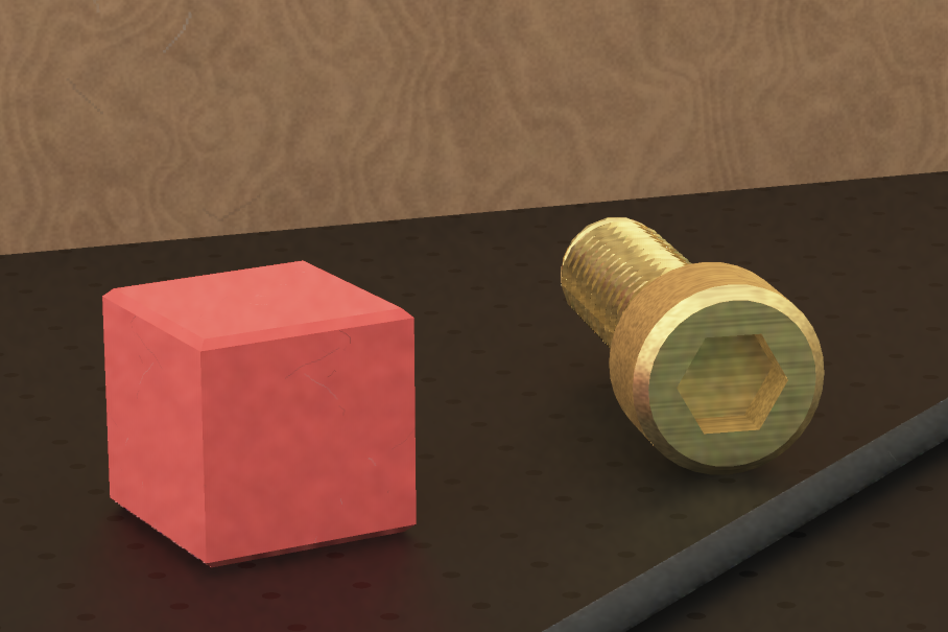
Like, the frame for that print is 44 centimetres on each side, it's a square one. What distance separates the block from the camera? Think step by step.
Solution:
Physical span ≈ 4.8 cm
Opposite edges: (108, 419), (413, 408)
Apparent span = √((413 - 108)² + (419 - 408)²) = 305 px
Focal length ≈ 3460 px
Distance from the camera = focal length × physical span / apparent span = 3460 × 4.8 / 305 = 54.5 cm
